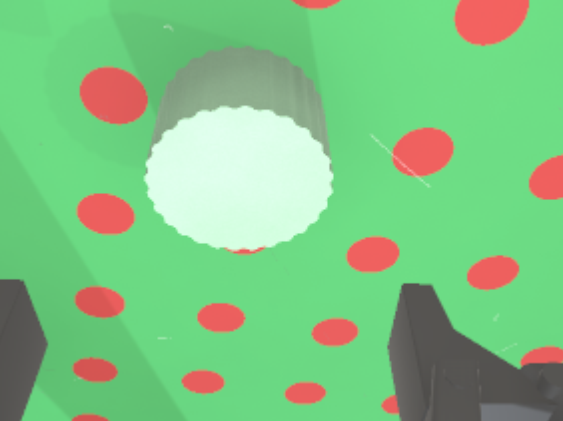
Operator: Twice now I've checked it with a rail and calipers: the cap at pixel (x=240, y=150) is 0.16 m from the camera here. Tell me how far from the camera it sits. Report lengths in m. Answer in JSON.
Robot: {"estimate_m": 0.16}
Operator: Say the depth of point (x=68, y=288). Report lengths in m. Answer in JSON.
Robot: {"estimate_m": 0.244}
